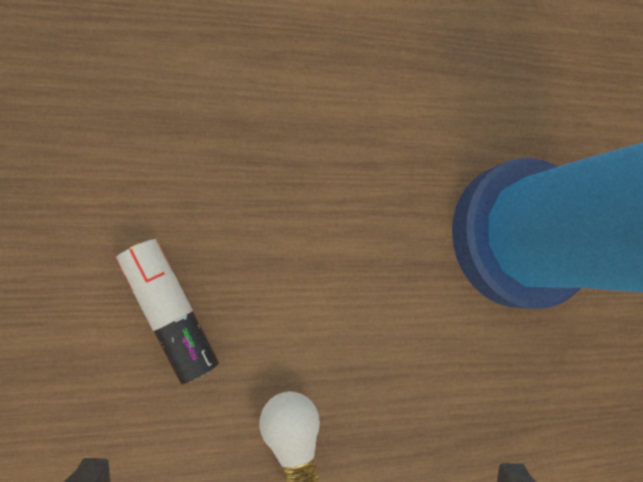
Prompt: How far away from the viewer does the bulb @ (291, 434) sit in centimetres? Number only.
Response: 25.6

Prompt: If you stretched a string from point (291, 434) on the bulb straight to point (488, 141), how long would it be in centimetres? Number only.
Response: 21.1

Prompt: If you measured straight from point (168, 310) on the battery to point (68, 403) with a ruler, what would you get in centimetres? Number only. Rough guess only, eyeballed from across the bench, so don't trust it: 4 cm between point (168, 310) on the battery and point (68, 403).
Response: 6.7

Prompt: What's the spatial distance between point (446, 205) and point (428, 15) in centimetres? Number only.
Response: 12

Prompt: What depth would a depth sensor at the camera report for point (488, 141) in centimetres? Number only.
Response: 33.5

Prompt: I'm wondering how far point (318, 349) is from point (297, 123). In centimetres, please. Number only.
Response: 12.8

